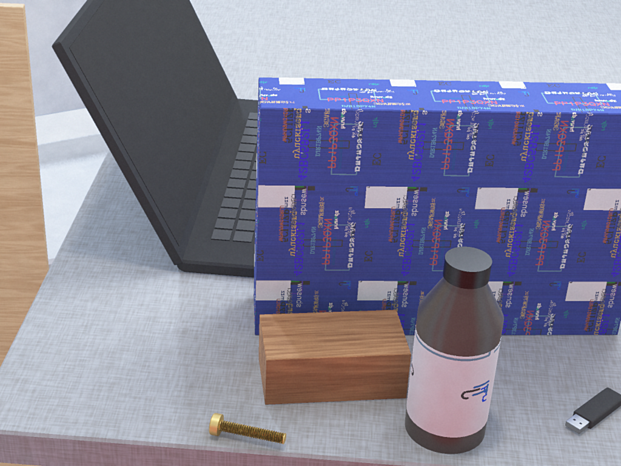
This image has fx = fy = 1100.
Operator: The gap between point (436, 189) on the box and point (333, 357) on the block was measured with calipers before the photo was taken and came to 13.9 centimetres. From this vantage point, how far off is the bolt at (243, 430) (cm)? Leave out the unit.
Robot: 72.2
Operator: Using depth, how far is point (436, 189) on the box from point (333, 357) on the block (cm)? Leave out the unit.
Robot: 13.9
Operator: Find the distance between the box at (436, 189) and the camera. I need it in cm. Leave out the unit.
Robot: 77.3
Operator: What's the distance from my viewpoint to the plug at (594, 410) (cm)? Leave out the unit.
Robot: 75.9
